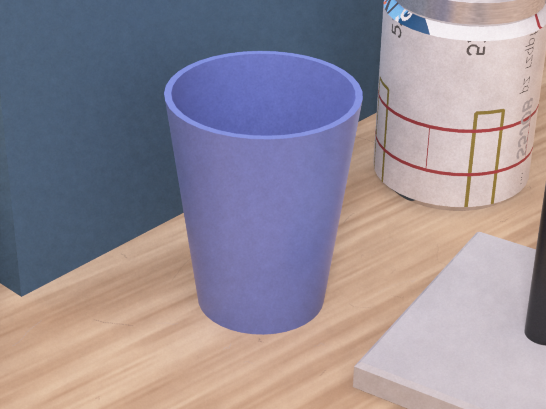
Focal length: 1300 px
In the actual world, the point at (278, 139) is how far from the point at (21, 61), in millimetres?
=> 120 mm
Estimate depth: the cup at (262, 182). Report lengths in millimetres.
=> 530 mm
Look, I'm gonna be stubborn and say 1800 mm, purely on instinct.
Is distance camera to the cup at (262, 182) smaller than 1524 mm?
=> yes
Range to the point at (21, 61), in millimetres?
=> 552 mm
